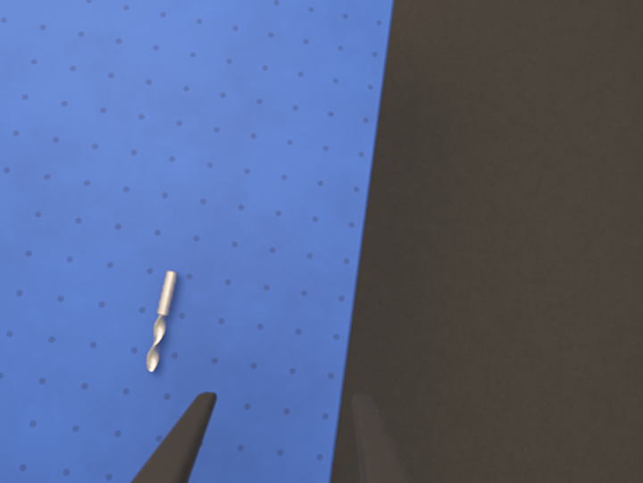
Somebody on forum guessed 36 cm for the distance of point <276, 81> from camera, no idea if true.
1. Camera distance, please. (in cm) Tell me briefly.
Point <276, 81> is at a depth of 34.4 cm.
